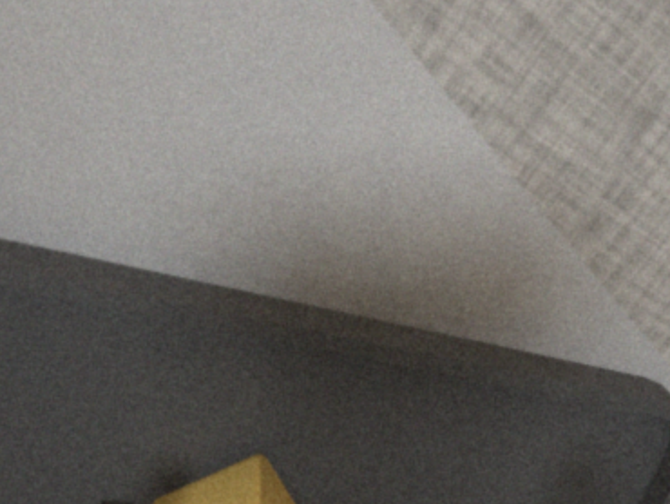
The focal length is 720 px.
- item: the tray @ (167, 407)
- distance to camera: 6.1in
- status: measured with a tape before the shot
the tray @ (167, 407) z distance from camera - 6.1in
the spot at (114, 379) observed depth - 5.9in
